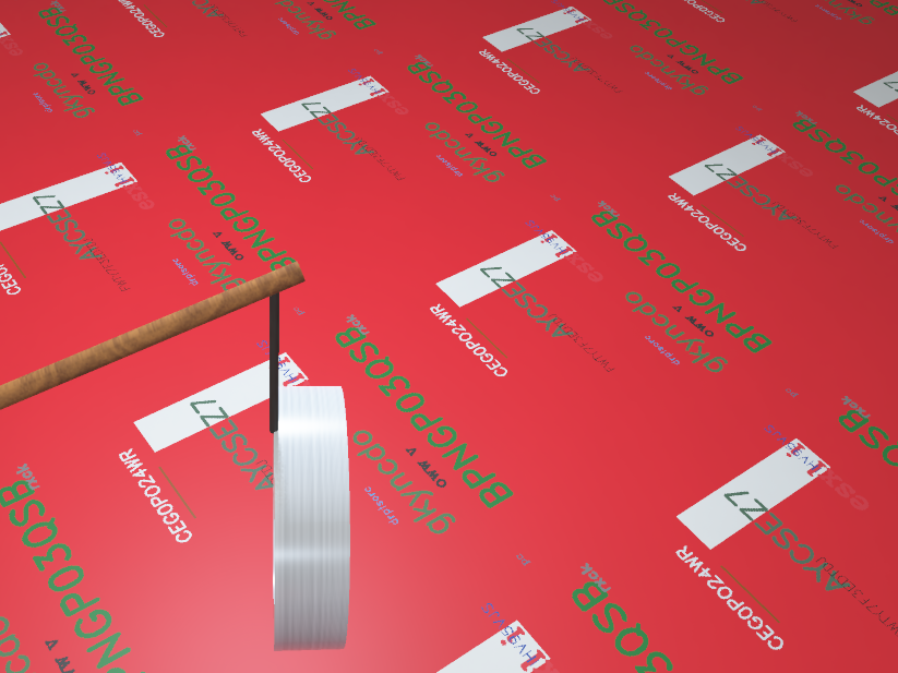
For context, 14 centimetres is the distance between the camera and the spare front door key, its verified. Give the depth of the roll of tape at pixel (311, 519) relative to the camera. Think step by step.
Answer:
Physical span: about 2.4 cm
Endpoints: (273, 518), (349, 518)
Span in the image = 349 - 273 = 76 px
Focal length: about 1150 px
Distance from the camera = focal length * physical span / span in the image = 1150 * 2.4 / 76 = 36.3 cm
